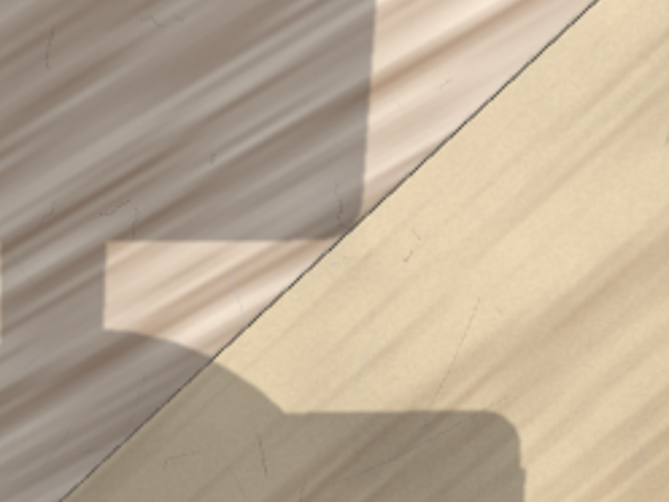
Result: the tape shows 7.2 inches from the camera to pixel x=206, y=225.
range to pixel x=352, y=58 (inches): 7
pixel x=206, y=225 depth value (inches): 7.2
